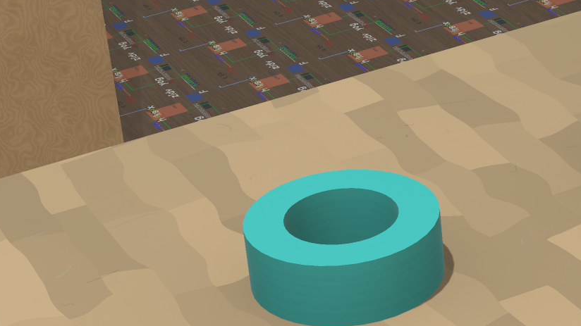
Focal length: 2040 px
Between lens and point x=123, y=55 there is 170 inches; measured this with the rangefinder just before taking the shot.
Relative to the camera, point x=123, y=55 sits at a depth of 170 inches.
